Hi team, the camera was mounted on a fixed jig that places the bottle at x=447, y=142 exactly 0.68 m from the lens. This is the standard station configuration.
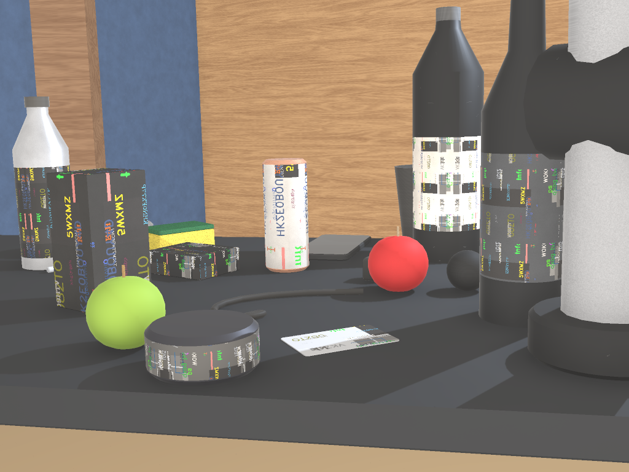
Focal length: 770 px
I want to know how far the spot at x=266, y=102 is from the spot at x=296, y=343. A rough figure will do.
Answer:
about 2.77 m
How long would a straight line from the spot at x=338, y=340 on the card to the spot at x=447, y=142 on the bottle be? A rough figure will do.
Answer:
about 0.28 m
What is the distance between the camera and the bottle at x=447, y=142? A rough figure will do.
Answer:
0.68 m
